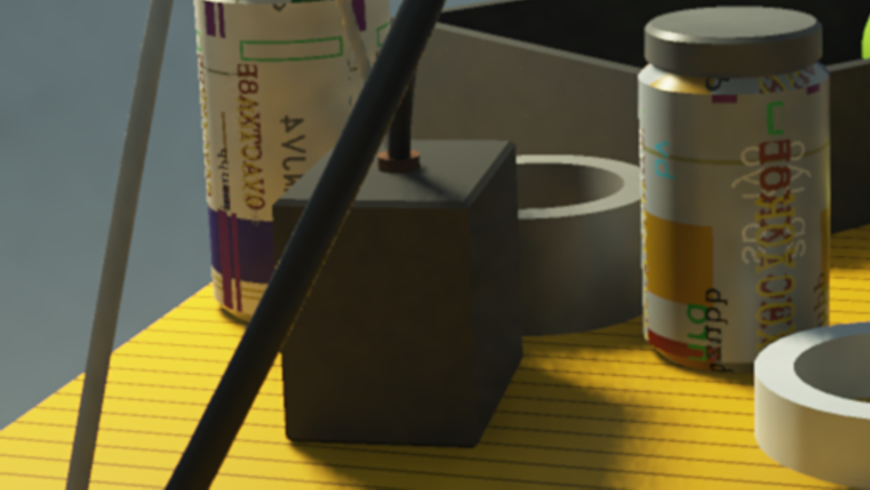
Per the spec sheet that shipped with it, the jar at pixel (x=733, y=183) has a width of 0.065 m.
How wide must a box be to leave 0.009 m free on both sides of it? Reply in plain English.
Going by the figure you gave, it's 0.083 m.

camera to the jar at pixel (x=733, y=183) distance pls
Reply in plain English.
The jar at pixel (x=733, y=183) sits 0.759 m from the camera.

